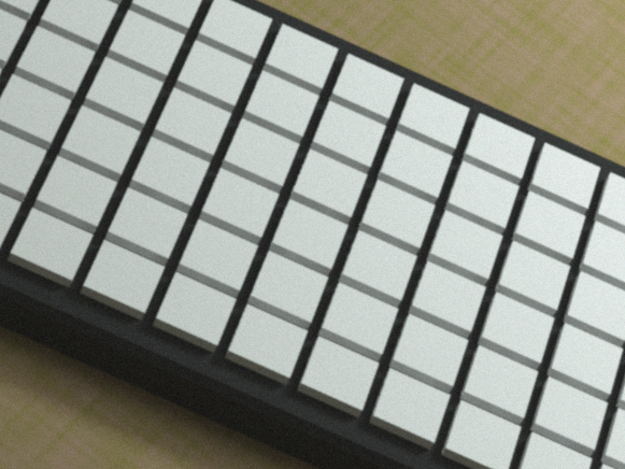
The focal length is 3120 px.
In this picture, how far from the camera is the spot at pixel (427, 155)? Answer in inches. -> 31.8 inches from the camera.
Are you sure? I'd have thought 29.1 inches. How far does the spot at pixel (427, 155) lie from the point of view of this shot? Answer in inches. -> 31.8 inches, roughly.
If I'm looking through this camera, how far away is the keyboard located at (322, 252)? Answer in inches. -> I'd estimate 30.5 inches.
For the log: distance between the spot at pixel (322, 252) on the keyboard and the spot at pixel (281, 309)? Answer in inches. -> Approximately 0.9 inches.
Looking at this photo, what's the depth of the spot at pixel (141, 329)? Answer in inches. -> It's about 29.3 inches away.
